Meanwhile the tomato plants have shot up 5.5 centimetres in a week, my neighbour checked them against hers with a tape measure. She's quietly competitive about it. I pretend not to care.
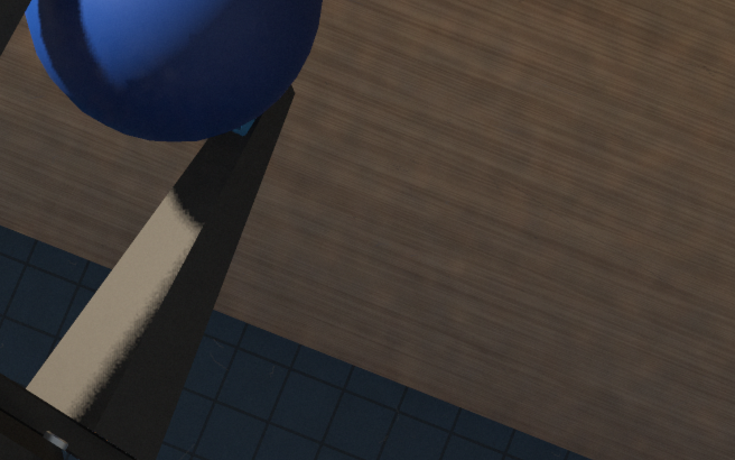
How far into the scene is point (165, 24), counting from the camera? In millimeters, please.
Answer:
Around 569 millimetres.
